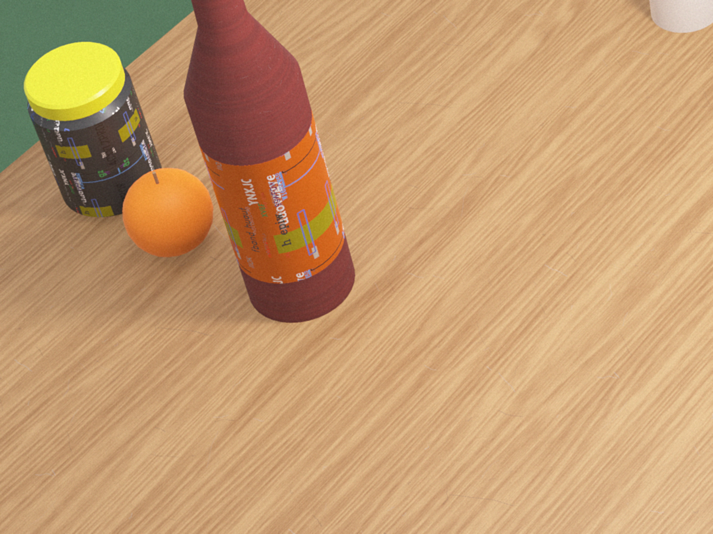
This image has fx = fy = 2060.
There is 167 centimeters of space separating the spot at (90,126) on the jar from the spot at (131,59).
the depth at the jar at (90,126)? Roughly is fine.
145 centimeters.
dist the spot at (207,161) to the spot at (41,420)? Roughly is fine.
22 centimeters.
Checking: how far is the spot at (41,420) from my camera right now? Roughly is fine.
139 centimeters.
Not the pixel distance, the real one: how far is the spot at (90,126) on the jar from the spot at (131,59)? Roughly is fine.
167 centimeters.
